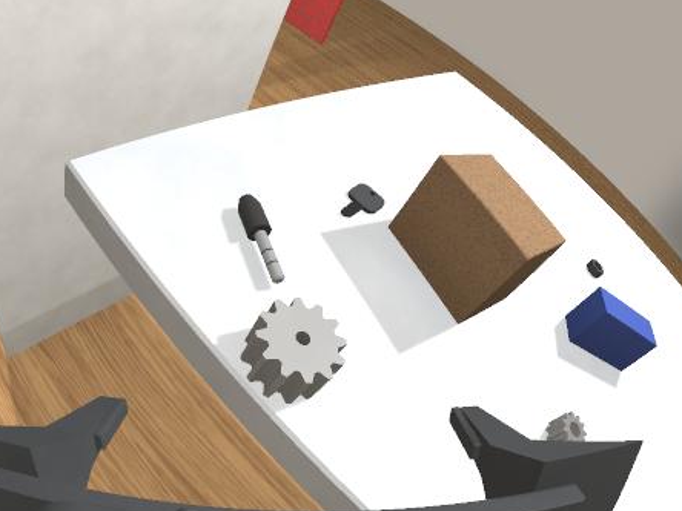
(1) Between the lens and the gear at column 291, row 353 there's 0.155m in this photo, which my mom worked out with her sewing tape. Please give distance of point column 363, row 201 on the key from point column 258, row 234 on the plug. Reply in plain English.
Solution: Straight line: 0.082m.
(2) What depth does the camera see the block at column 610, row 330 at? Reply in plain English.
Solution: That's 0.261m.
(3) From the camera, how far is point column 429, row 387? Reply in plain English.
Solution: 0.199m from the camera.
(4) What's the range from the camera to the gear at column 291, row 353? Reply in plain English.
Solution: It's 0.155m.
